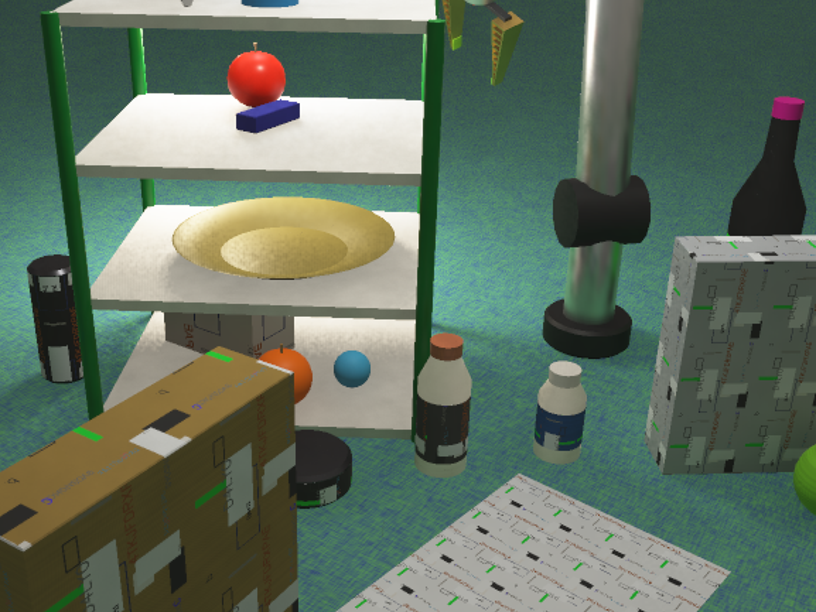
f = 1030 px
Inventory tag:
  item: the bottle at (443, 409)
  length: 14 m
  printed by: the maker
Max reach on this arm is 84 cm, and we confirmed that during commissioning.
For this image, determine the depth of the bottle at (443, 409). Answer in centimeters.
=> Approximately 93.7 cm.
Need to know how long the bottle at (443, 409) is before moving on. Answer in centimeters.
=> I think there's been a mix-up: it looks like 13.9 cm, not 14 m.
